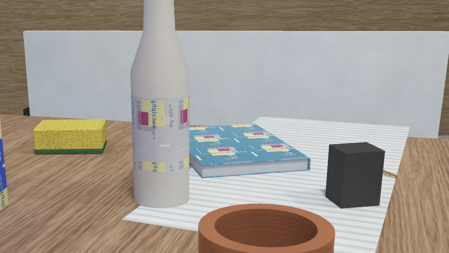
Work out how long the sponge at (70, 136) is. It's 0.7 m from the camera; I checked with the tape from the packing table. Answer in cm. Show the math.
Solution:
Depth = 70.0 cm (from the question)
Opposite edges: (33, 137), (106, 136)
Size in pixels = sqrt((106 - 33)**2 + (137 - 136)**2) = 73 px
Focal length ~ 610 px
Actual size = depth * size in pixels / focal length = 70.0 * 73 / 610 = 8.4 cm
